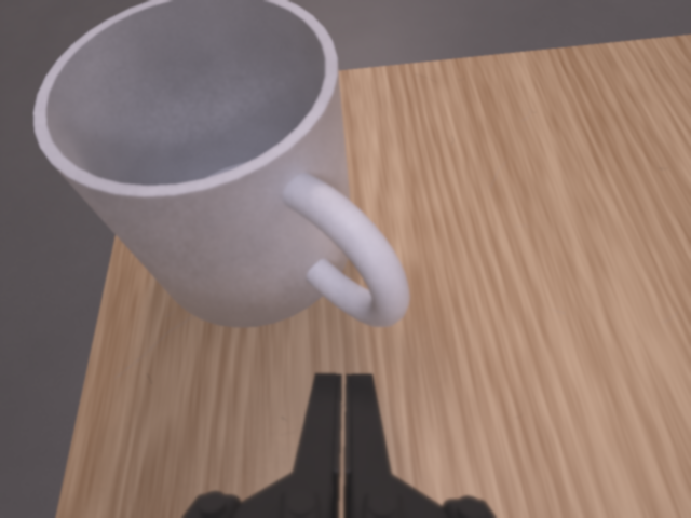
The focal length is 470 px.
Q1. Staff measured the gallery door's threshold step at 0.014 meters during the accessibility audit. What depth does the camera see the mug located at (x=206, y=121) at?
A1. 0.179 meters

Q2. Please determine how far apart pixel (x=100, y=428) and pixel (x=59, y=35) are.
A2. 0.231 meters

